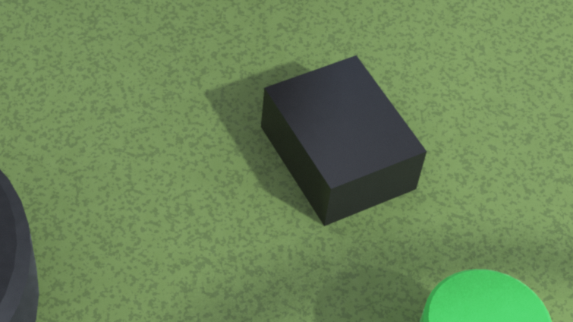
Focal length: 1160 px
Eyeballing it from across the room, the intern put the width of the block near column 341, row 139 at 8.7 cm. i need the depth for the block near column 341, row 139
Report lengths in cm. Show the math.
True size ≈ 4.5 cm
Edges: (289, 170), (392, 104)
Size in the image = √((392 − 289)² + (170 − 104)²) = 122 px
Distance from the camera = focal length × true size / size in the image = 1160 × 4.5 / 122 = 42.8 cm
